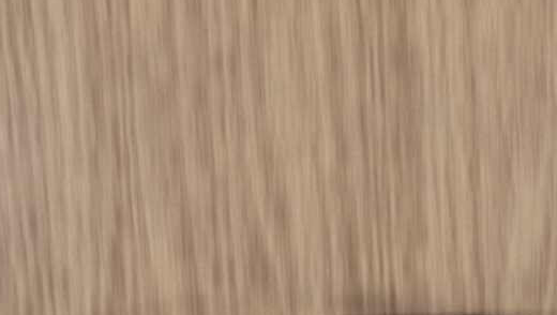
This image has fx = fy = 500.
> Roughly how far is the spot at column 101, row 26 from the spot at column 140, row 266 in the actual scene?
7.1 cm
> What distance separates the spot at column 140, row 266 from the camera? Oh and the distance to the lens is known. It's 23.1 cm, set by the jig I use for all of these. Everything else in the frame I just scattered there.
23.1 cm
